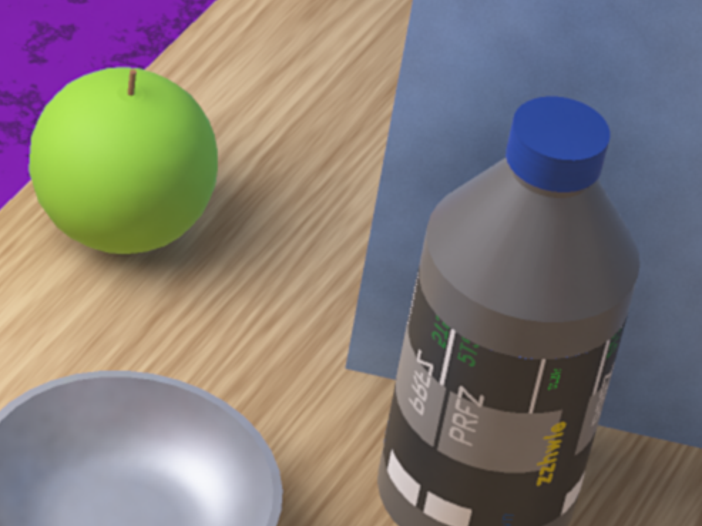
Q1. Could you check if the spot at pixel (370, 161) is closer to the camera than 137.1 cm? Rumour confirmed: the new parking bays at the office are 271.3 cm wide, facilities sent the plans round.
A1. yes

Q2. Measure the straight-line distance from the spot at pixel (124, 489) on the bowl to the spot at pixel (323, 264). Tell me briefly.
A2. Around 14.2 cm.

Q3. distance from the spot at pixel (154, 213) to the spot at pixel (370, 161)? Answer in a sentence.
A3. I get 12.2 cm.

